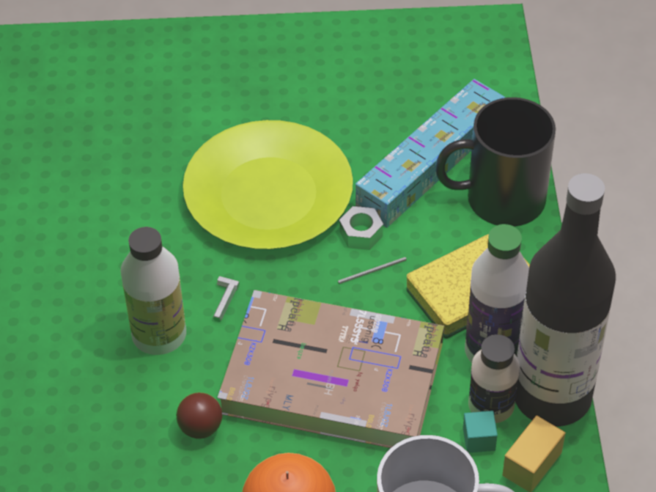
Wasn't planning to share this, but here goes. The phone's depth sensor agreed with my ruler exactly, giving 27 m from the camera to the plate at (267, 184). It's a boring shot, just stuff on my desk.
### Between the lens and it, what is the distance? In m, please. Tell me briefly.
27 m can't be right. It looks like about 1.78 m.

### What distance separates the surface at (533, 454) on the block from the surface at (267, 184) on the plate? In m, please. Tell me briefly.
0.43 m or so.

